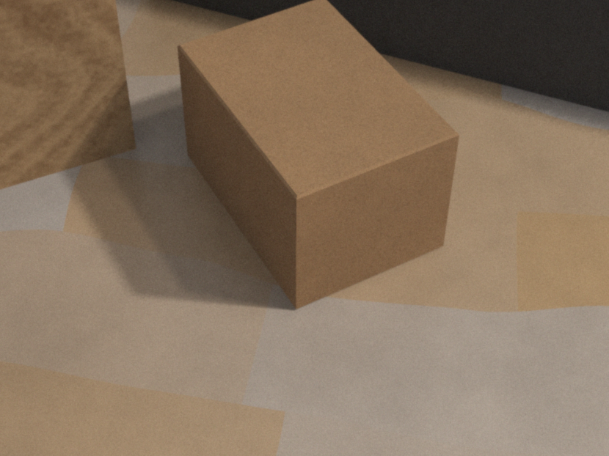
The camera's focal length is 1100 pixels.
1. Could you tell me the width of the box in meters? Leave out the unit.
0.087
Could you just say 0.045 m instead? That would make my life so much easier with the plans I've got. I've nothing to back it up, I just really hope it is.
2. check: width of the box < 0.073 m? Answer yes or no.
no
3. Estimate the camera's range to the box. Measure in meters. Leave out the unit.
0.373
